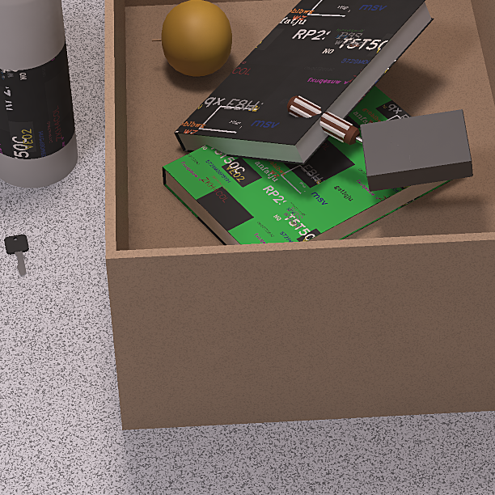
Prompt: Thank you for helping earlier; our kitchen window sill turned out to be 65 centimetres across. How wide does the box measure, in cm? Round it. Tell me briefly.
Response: It's about 7 centimetres across.

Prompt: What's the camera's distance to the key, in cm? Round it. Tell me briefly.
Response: The key sits about 175 centimetres away.

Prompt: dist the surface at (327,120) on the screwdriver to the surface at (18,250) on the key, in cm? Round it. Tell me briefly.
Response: roughly 32 centimetres

